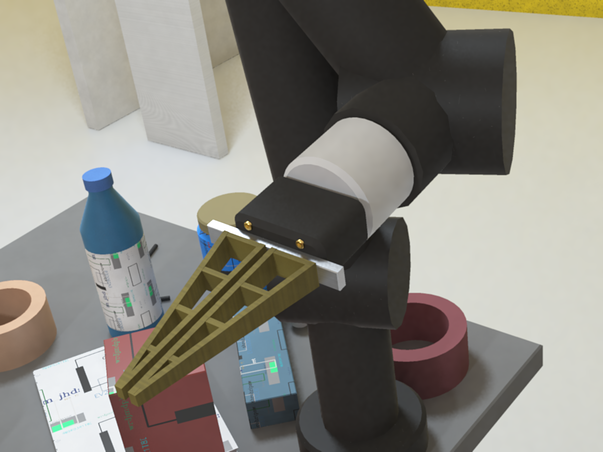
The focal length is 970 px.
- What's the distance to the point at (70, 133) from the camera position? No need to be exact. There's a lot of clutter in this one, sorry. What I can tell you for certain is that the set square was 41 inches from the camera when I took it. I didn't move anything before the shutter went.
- About 126 inches.
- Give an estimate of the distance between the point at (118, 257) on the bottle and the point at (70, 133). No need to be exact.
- About 90 inches.
